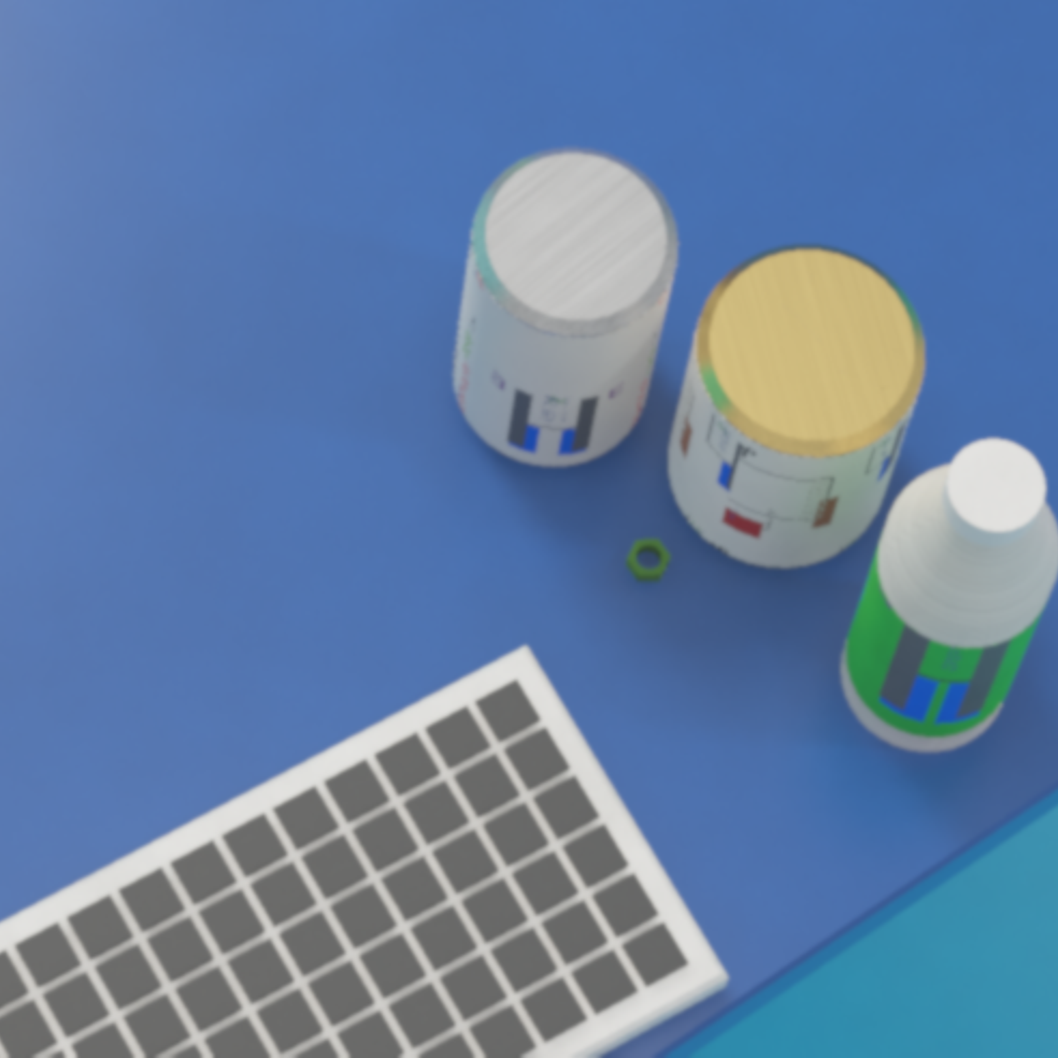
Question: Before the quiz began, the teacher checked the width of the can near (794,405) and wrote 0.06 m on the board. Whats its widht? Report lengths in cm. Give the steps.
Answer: Physical size ≈ 6.0 cm (as stated)
No estimate is needed, so the answer is 6.0 cm.
